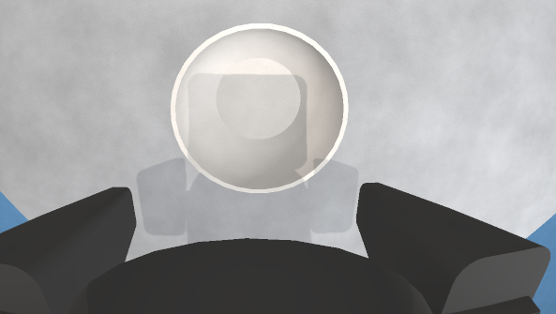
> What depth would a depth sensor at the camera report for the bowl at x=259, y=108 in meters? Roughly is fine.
About 0.26 meters
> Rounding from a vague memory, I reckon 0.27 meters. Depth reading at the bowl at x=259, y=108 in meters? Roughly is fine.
About 0.26 meters
